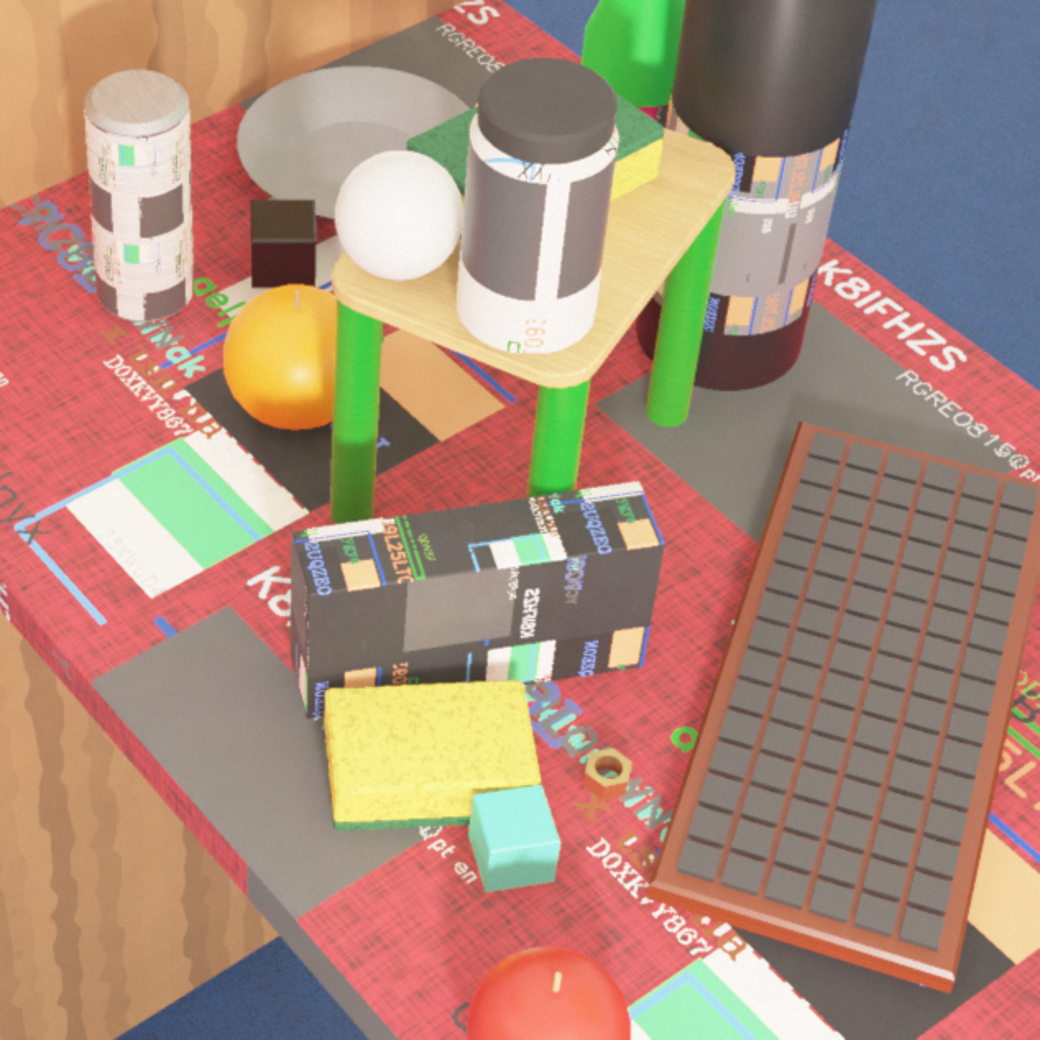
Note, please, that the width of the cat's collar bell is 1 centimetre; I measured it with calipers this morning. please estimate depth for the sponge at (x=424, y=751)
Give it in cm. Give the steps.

Real size ≈ 6.3 cm
Opposite edges: (428, 685), (435, 825)
Apparent size = √((435 − 428)² + (825 − 685)²) = 140 px
Focal length ≈ 2400 px
Depth = focal length × real size / apparent size = 2400 × 6.3 / 140 = 108.0 cm
